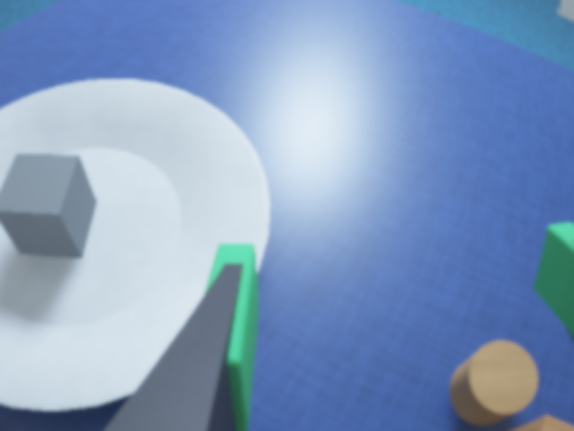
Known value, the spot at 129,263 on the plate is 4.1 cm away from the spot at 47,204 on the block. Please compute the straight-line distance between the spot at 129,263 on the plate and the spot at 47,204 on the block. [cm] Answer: 4.1 cm
